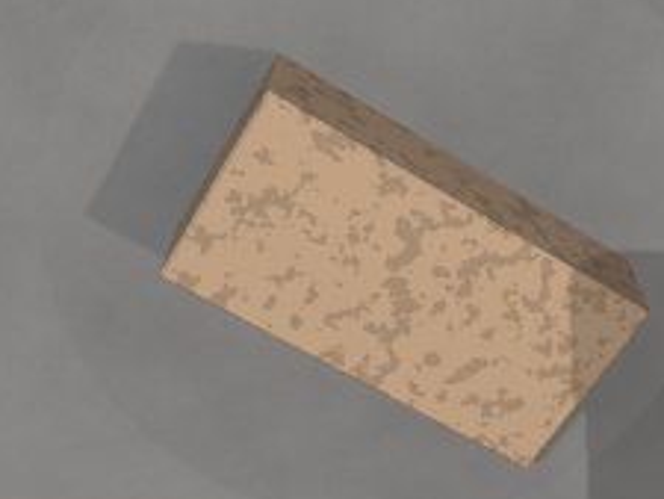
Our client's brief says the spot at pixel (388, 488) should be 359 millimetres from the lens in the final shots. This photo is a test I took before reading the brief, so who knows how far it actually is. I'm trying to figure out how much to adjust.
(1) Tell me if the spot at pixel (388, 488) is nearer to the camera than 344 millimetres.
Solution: Yes
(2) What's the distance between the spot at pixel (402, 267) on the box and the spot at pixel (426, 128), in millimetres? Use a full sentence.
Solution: The Euclidean distance from the spot at pixel (402, 267) on the box to the spot at pixel (426, 128) measures 32 millimetres.
